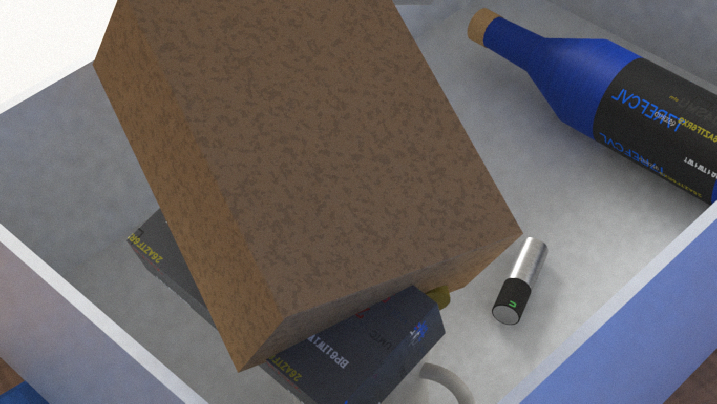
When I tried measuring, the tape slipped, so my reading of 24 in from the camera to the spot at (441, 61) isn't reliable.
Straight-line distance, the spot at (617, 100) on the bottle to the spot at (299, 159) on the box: 15 in.
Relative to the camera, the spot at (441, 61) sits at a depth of 44 in.
